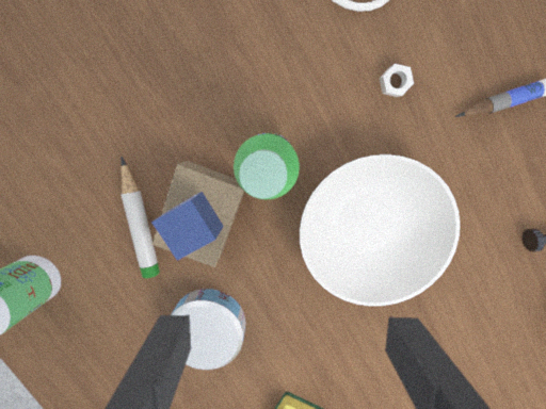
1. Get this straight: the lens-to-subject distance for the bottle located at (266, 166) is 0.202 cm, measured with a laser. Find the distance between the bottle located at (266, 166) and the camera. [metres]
It looks closer to 0.202 m, so I'd double-check that 0.202 cm.
